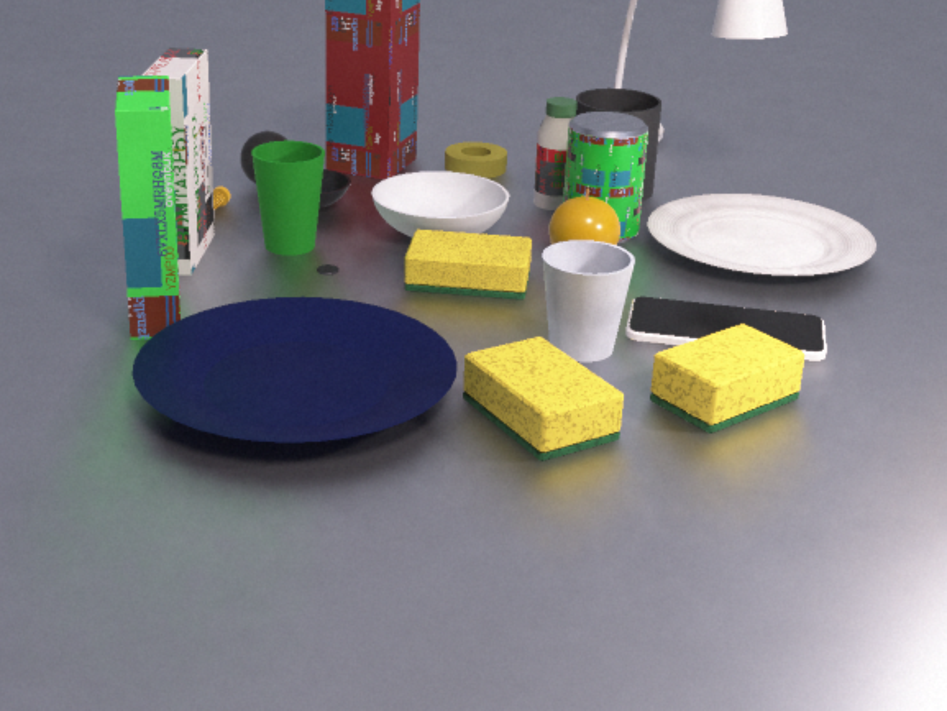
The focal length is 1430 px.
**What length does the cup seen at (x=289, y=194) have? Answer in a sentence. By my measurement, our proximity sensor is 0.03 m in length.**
It's about 0.1 m long.

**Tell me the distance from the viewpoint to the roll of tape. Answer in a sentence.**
I'd say 1.5 m.

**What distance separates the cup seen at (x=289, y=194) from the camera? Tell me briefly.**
Looks like 1.27 m.

